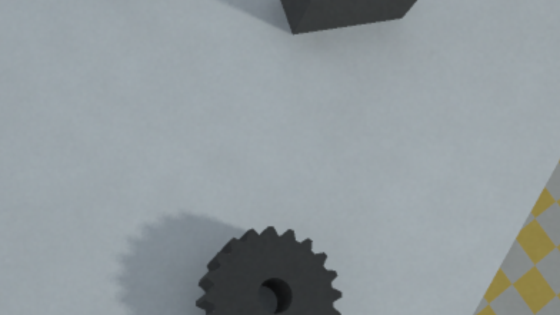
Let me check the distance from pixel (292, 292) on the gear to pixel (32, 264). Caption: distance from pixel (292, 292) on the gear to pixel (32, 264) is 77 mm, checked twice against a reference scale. 77 mm.
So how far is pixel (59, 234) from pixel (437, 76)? 153 mm.
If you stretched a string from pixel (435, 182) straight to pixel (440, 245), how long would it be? 23 mm.
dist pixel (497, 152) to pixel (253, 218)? 102 mm.
